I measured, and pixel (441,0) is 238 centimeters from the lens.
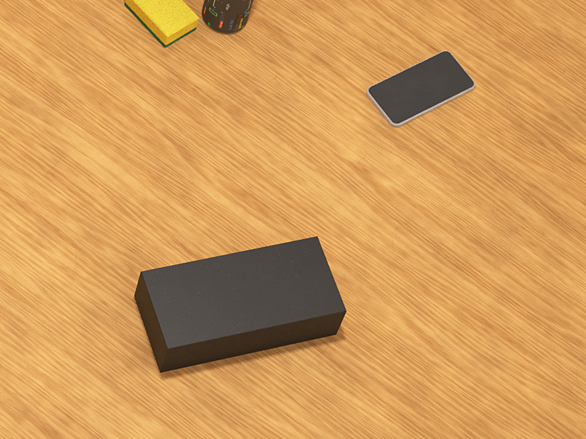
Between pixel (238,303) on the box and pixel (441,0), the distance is 49 centimeters.
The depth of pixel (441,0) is 238 centimeters.
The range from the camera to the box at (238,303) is 208 centimeters.
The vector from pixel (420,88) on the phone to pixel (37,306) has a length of 49 centimeters.
